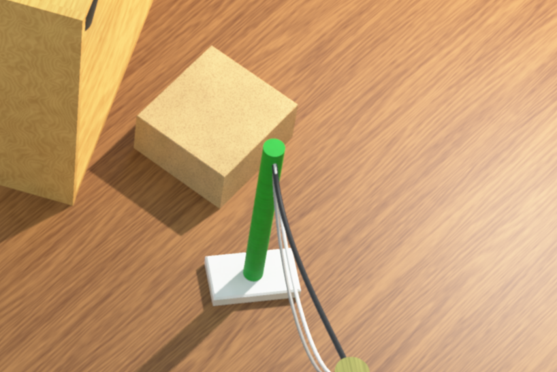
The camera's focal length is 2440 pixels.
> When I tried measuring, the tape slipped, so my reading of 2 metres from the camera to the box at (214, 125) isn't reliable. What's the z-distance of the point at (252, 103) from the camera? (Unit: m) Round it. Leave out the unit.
2.6
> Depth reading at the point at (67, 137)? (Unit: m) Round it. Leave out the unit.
2.4
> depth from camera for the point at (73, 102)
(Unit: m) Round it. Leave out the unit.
2.4
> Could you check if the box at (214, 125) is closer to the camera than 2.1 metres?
no
